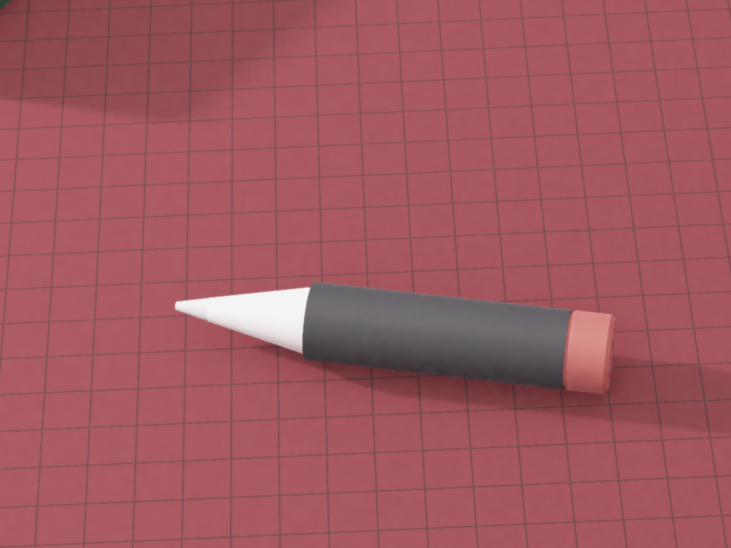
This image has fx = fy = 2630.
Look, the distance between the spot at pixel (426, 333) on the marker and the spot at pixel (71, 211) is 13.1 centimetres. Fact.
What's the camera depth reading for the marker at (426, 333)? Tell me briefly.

75 centimetres.

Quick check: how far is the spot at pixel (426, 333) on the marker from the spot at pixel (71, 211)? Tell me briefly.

Using the given value, 13.1 centimetres.

